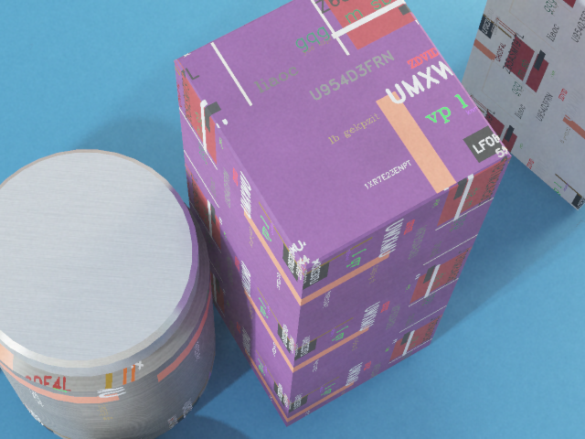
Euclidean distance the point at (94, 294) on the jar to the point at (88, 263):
0.4 inches
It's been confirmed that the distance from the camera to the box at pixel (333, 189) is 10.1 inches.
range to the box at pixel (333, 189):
10.1 inches
